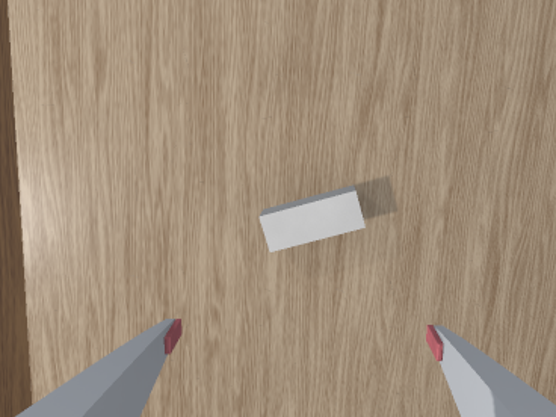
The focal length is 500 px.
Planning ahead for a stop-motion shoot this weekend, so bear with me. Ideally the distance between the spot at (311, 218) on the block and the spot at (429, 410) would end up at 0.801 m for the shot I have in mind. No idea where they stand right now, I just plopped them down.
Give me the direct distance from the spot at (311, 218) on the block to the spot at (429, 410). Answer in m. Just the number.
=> 0.208
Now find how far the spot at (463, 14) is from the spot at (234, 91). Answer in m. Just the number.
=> 0.181
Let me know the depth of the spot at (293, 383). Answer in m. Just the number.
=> 0.437
